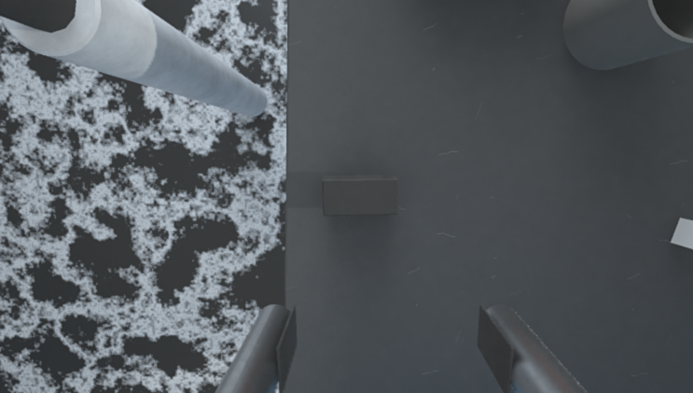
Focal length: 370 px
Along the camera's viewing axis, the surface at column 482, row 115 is 37.1 cm out.
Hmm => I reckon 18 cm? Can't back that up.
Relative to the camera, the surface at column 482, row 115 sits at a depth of 37.1 cm.
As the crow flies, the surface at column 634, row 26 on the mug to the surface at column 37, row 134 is 135.7 cm.
